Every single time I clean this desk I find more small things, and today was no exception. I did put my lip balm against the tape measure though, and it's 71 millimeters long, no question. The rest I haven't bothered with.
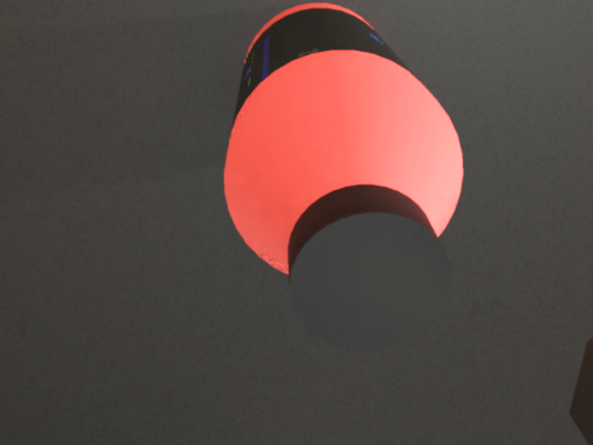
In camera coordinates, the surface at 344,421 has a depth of 347 millimeters.
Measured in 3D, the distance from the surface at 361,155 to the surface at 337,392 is 231 millimeters.
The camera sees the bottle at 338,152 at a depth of 133 millimeters.
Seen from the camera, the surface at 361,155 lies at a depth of 132 millimeters.
